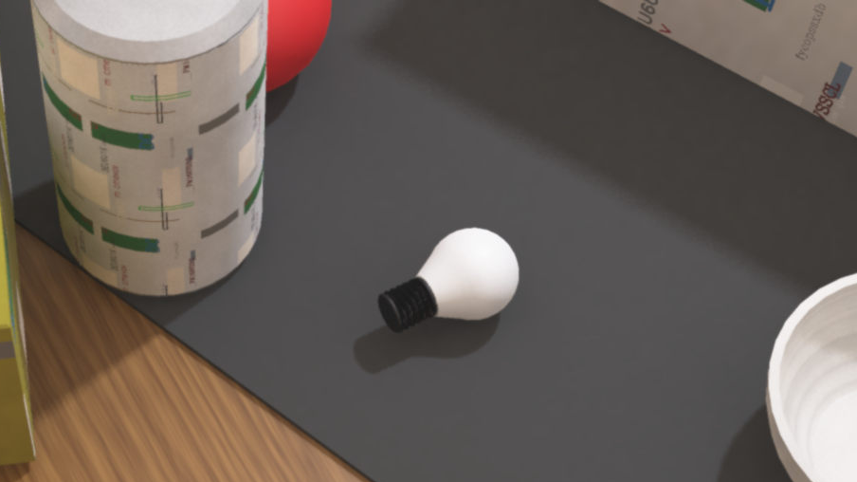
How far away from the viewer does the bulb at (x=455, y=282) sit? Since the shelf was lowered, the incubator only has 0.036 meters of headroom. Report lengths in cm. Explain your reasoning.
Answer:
Actual span ~ 2.4 cm
Edge pixels: (441, 241), (453, 317)
Span in pixels = sqrt((453 - 441)**2 + (317 - 241)**2) = 77 px
Focal length ~ 1840 px
Distance = focal length * actual span / span in pixels = 1840 * 2.4 / 77 = 57.4 cm
